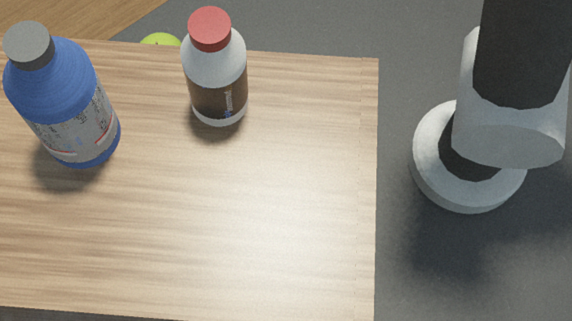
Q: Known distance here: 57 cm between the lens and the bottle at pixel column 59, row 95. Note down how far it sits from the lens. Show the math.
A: Distance from the camera ≈ 57.0 cm (as stated)
So the depth is 57.0 cm.
